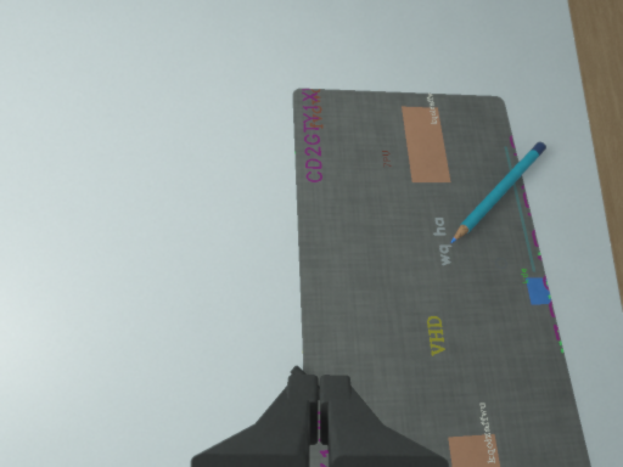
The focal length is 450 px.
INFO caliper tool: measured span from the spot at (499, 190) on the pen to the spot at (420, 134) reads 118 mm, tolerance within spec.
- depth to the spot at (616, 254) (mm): 2039
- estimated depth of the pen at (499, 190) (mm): 540
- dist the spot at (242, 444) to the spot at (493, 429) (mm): 404
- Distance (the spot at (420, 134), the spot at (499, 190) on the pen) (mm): 118
